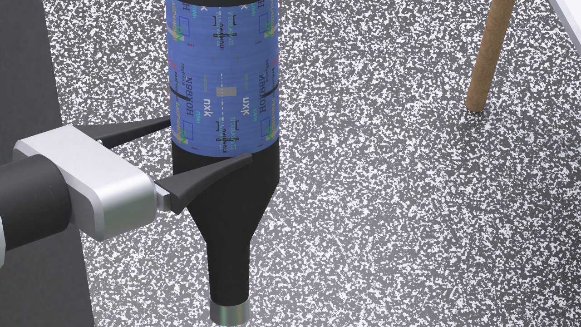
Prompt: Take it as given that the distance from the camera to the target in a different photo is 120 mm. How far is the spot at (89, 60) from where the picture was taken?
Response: 2469 mm

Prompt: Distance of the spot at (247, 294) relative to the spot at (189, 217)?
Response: 1081 mm

